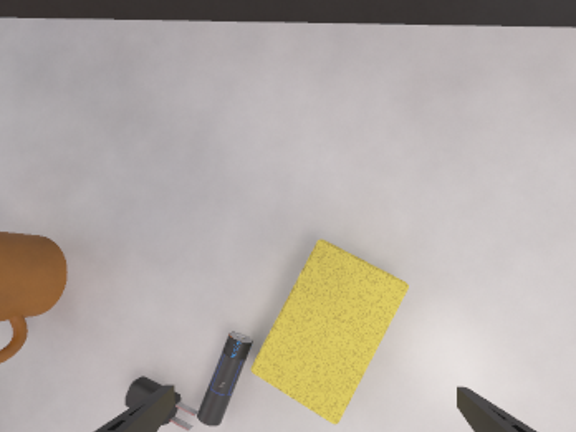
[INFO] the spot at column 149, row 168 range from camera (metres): 0.315
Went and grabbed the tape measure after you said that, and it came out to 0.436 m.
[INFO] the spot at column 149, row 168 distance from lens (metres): 0.436
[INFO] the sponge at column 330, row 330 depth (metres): 0.319
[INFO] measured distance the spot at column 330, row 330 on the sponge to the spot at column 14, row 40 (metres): 0.623
